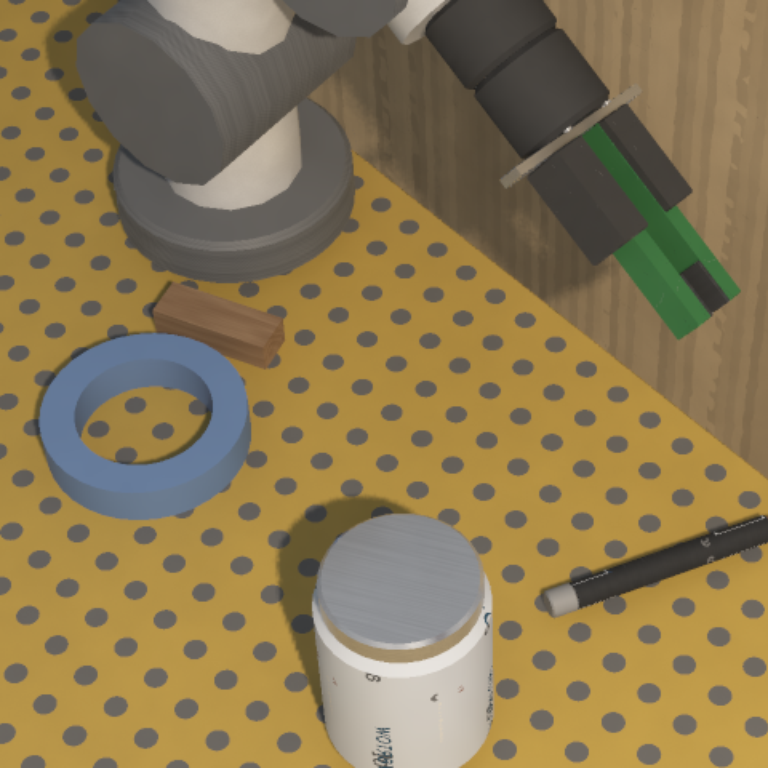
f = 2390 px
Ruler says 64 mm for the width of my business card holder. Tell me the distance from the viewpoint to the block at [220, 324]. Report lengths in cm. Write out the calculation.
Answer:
True size ~ 2.9 cm
Endpoints: (211, 346), (227, 299)
Size in pixels = sqrt((227 - 211)**2 + (346 - 299)**2) = 50 px
Distance = focal length * true size / size in pixels = 2390 * 2.9 / 50 = 138.6 cm
